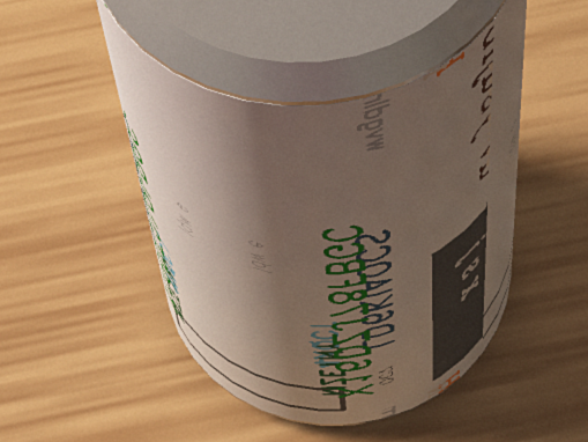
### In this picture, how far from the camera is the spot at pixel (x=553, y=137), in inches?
about 18 inches

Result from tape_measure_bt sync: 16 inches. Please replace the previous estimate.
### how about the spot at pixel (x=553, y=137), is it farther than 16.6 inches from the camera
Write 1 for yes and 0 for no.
0

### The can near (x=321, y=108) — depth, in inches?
about 11.4 inches

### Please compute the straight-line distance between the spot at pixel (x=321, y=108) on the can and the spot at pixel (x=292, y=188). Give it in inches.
about 0.8 inches

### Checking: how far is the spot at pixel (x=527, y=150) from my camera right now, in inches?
about 16 inches

